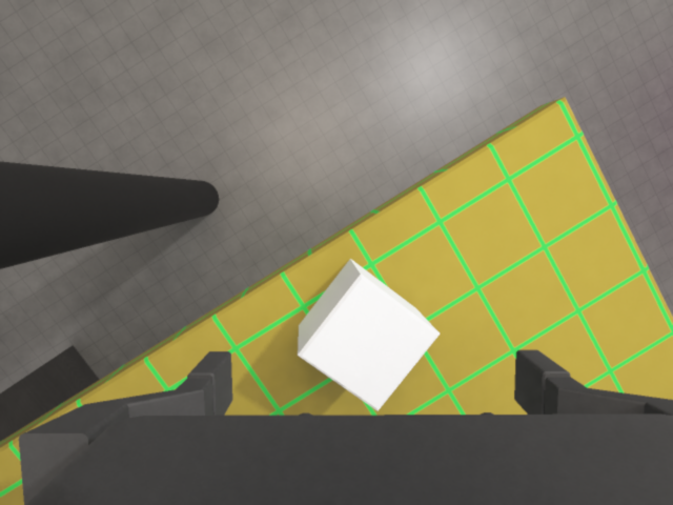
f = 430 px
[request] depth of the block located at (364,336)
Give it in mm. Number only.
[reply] 204
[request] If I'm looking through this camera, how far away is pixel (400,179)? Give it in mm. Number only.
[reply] 1126
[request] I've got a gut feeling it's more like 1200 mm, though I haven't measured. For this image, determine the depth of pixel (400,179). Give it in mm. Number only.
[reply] 1126
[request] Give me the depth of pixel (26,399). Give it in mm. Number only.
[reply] 904
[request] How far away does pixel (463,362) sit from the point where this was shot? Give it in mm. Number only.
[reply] 262
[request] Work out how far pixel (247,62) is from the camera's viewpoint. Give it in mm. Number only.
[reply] 1058
